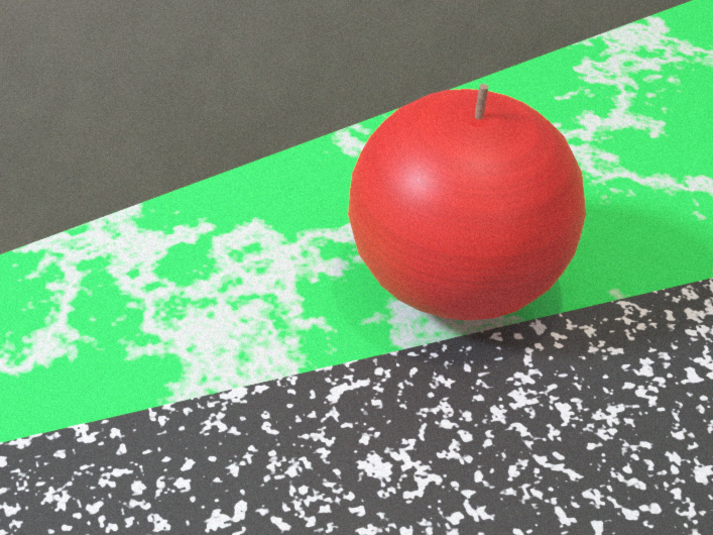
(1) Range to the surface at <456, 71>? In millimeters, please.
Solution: 1030 millimetres
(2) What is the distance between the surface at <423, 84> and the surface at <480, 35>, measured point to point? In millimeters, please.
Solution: 60 millimetres
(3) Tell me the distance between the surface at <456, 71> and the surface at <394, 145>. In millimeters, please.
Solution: 687 millimetres
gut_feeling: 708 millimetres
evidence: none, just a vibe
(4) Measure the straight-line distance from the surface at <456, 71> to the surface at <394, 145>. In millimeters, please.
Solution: 687 millimetres
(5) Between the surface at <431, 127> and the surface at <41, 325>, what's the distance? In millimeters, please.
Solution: 128 millimetres
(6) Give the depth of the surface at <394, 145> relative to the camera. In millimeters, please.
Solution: 358 millimetres
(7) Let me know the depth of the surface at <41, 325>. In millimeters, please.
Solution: 378 millimetres
